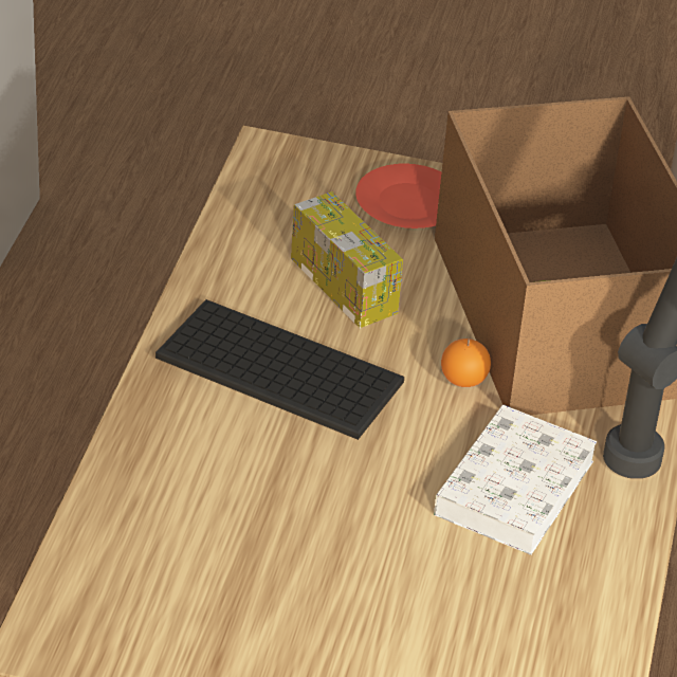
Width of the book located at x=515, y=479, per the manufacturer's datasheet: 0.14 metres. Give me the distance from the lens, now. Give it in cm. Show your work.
True size = 14.0 cm (your figure)
Opposite edges: (470, 448), (561, 509)
Apparent size = √((561 − 470)² + (509 − 448)²) = 110 px
Focal length ≈ 2260 px
Distance from the camera = focal length × true size ÷ apparent size = 2260 × 14.0 ÷ 110 = 287.6 cm
